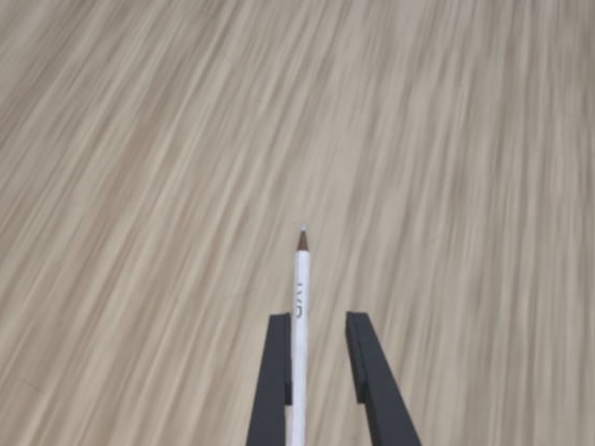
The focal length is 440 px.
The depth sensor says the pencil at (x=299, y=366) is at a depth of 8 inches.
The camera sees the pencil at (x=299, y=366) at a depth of 8 inches.
